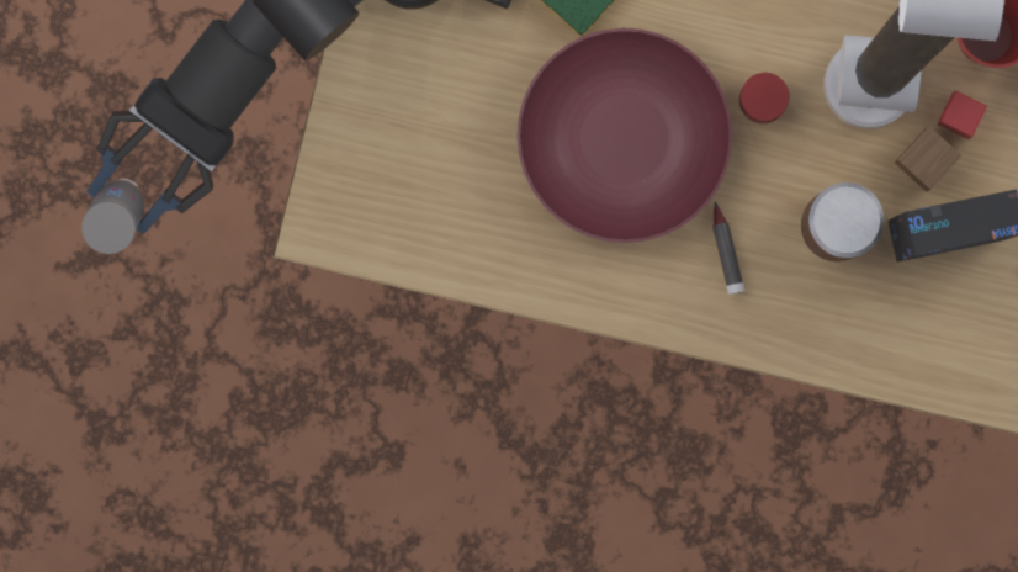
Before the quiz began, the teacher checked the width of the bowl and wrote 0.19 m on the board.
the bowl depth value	2.99 m
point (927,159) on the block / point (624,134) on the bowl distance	0.27 m
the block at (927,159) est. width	0.04 m
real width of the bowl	0.19 m
